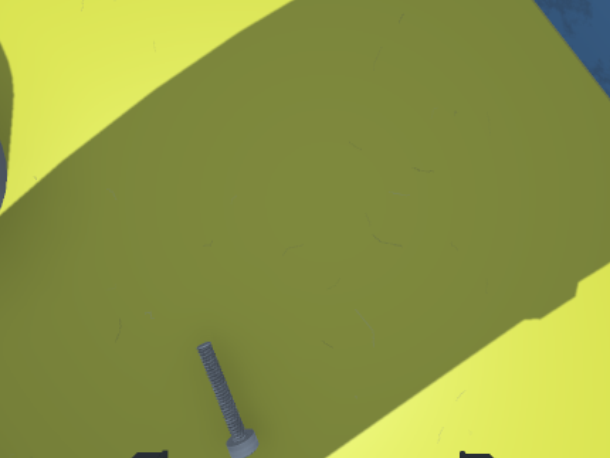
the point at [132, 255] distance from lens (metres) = 0.181
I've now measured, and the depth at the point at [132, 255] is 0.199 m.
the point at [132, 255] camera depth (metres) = 0.199
